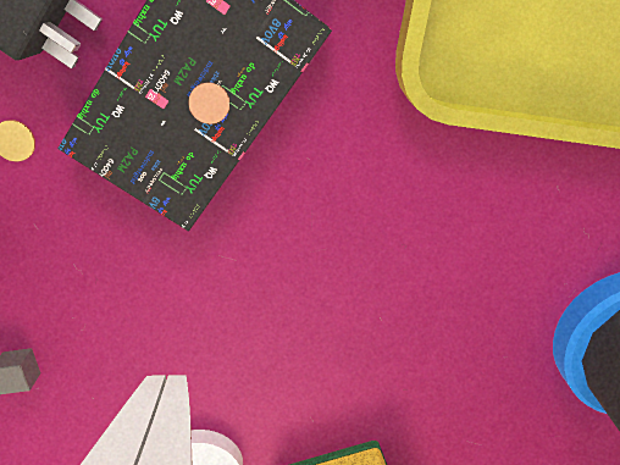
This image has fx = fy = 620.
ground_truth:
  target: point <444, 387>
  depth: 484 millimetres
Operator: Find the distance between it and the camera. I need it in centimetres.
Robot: 48.4 cm
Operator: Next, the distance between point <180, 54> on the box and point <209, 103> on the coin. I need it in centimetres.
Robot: approximately 3.2 cm
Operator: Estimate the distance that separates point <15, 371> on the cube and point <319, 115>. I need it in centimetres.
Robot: approximately 28 cm
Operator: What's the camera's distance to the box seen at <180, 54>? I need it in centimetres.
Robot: approximately 35.3 cm
